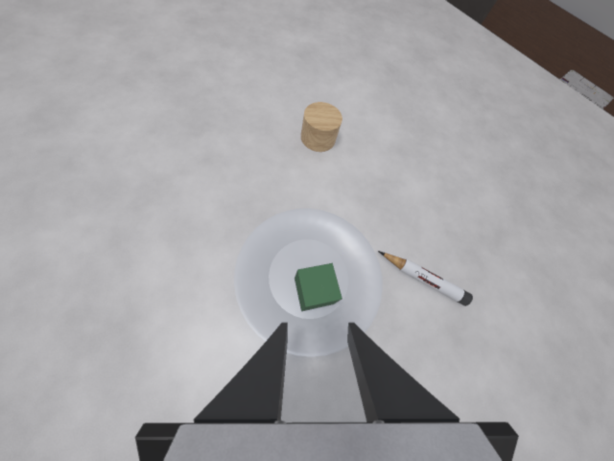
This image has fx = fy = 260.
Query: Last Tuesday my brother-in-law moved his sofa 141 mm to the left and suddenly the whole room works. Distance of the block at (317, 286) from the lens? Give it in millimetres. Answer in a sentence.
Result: The block at (317, 286) has a depth from the camera of 228 mm.
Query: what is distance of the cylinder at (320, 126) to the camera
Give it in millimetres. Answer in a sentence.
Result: The camera depth at the cylinder at (320, 126) is 309 mm.
